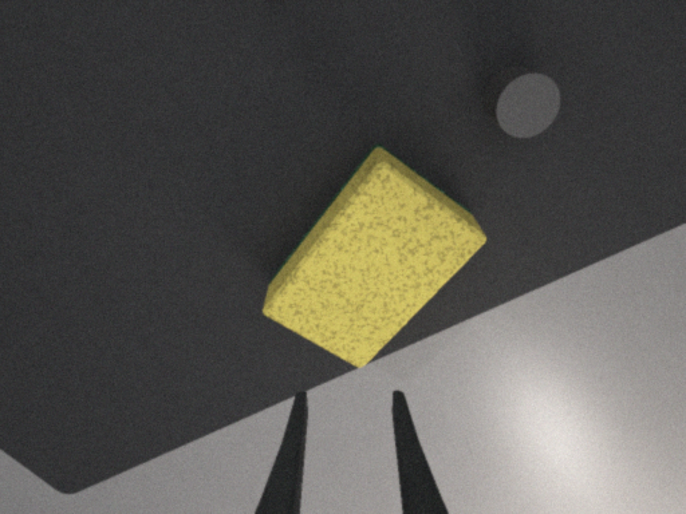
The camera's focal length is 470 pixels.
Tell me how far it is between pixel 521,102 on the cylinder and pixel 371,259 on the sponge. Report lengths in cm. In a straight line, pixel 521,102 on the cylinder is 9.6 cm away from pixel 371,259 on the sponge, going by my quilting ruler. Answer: 9.6 cm
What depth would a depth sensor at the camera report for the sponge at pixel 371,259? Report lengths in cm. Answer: 22.8 cm
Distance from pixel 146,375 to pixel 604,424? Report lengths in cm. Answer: 31.4 cm
